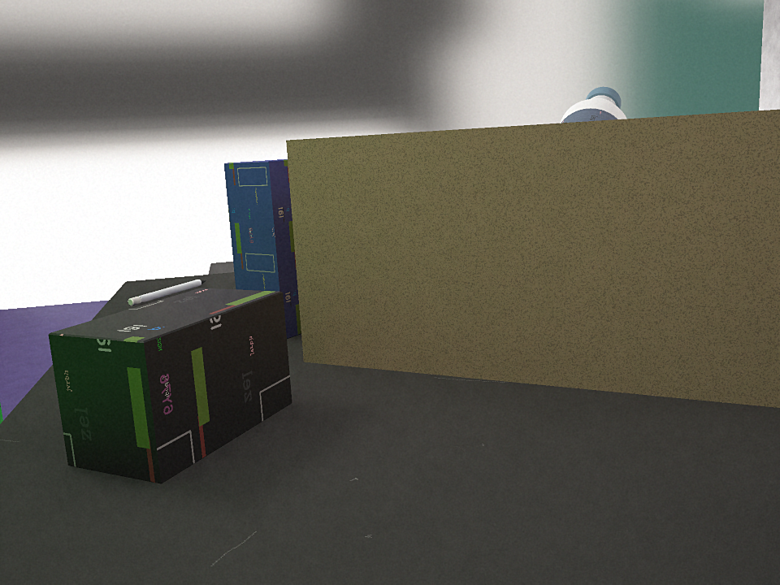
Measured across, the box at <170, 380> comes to 5.4 inches.
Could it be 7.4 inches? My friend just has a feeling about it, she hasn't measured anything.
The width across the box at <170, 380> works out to 5.4 inches.
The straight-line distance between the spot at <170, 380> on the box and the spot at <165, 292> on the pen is 20.4 inches.
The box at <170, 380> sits 14.5 inches from the camera.
